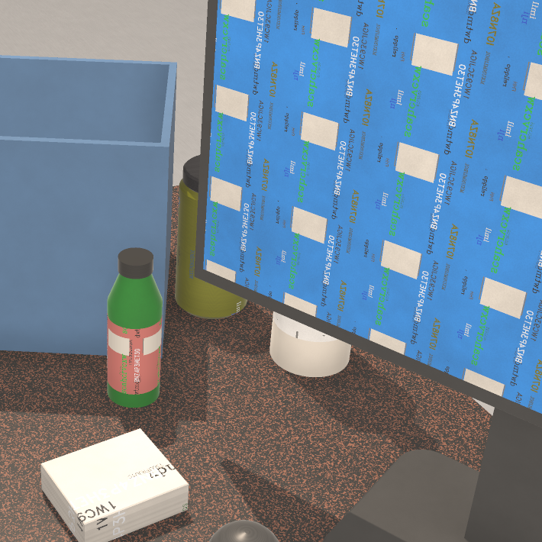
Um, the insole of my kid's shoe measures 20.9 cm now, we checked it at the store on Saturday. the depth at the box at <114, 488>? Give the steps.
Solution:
Real span: about 9.6 cm
Edges: (56, 509), (170, 464)
Span in pixels = sqrt((170 - 56)^2 + (509 - 464)^2) = 123 px
Focal length: about 1090 px
Distance from the camera = focal length * real span / span in pixels = 1090 * 9.6 / 123 = 85.1 cm
